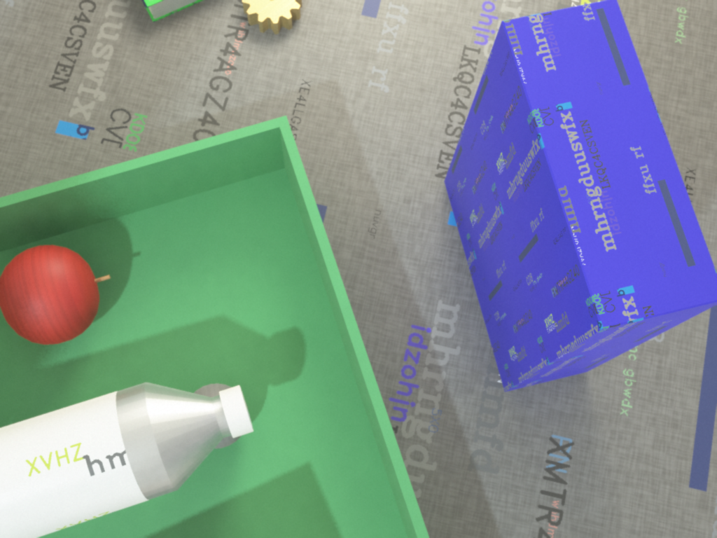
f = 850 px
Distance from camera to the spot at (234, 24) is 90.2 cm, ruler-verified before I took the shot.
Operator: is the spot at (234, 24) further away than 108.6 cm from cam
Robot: No
